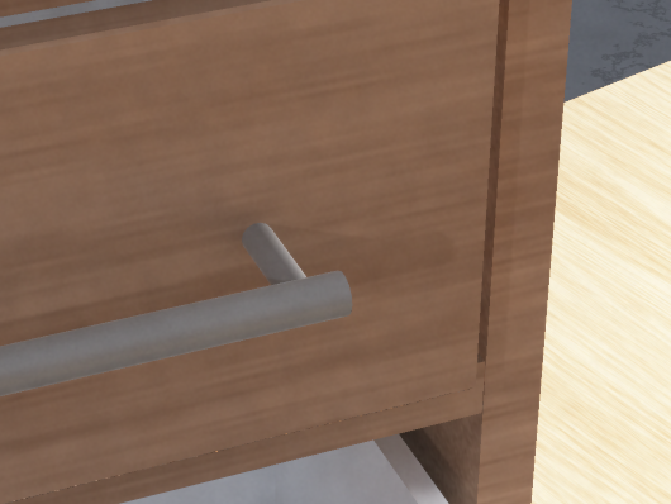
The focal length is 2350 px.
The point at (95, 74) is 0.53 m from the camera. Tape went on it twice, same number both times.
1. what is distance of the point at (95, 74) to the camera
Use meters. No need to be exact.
0.53
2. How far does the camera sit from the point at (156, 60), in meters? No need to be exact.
0.53
